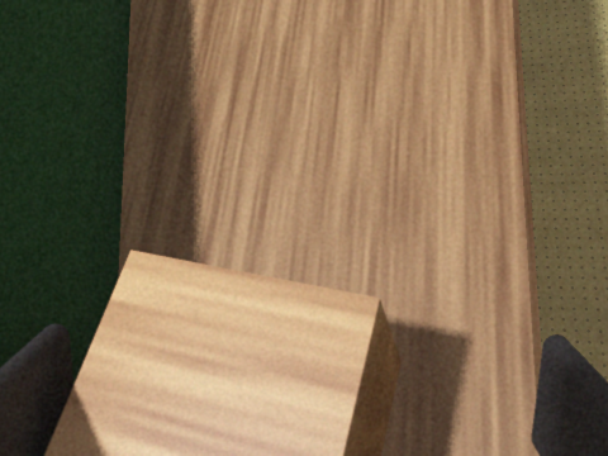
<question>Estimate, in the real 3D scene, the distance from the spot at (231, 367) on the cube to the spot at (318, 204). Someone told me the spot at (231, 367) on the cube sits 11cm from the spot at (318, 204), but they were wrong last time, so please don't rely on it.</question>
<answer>approx. 7cm</answer>
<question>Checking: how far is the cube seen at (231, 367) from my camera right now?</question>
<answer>approx. 9.2cm</answer>
